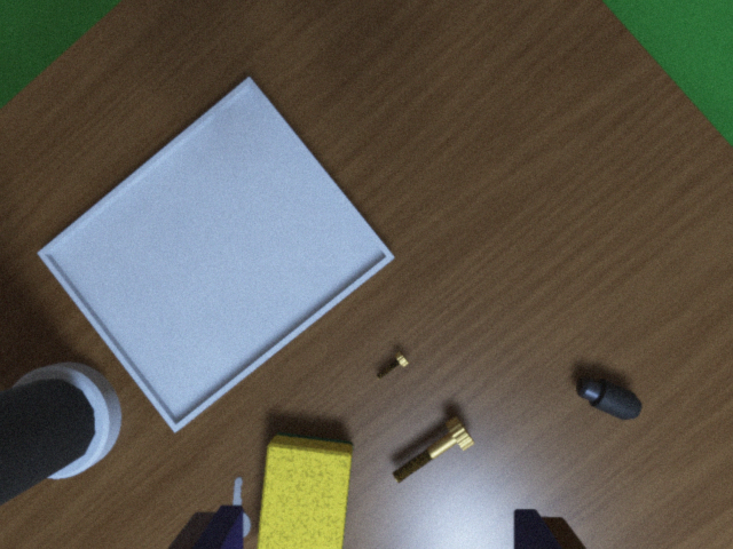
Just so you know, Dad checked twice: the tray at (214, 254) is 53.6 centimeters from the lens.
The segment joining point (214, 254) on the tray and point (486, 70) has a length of 36.1 centimeters.
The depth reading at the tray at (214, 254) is 53.6 centimeters.
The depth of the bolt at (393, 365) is 51.7 centimeters.
